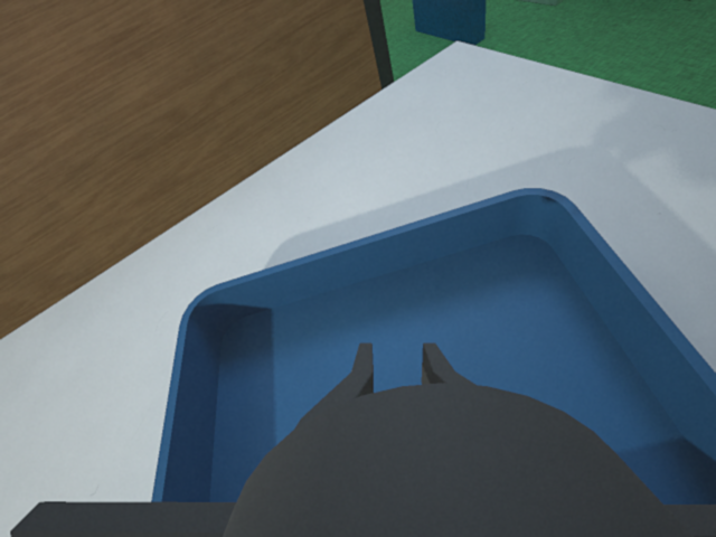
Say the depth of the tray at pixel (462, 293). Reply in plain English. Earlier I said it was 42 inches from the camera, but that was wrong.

It's about 9 inches away.

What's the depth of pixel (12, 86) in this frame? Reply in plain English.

It's 15 inches away.

